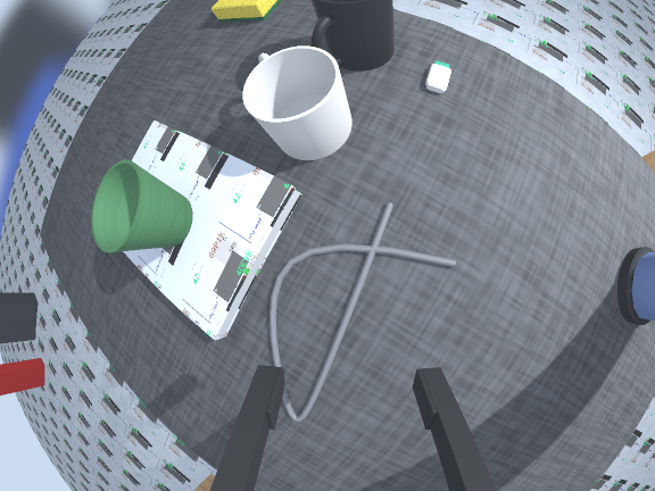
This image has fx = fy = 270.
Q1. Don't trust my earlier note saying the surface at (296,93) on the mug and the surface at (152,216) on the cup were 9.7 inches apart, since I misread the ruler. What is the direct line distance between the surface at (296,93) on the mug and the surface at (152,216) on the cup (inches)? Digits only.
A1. 7.4

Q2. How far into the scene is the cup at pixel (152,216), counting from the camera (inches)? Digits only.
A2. 7.6

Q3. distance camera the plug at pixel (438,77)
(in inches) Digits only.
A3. 9.1

